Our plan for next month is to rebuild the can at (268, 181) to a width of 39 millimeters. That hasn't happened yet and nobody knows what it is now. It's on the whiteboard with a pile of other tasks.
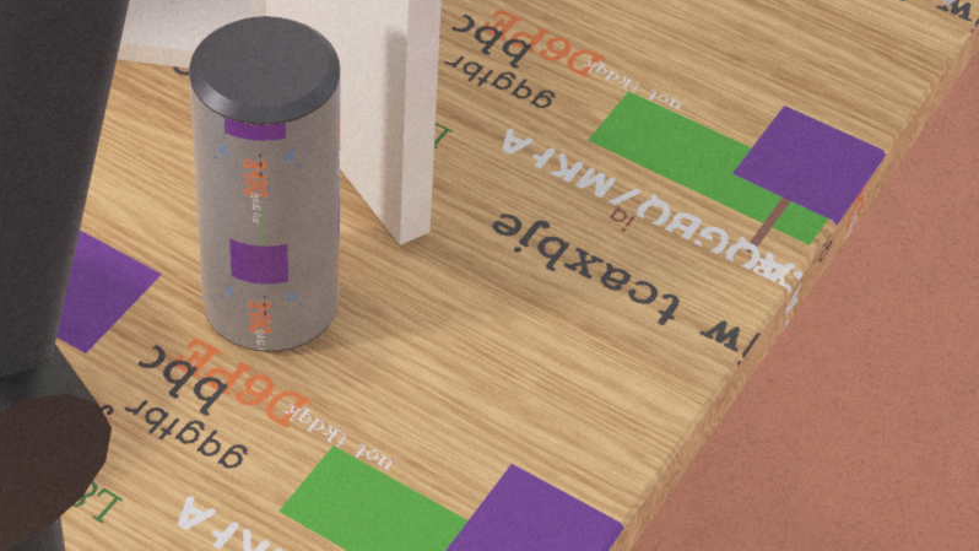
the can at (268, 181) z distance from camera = 815 millimeters
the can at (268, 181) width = 52 millimeters
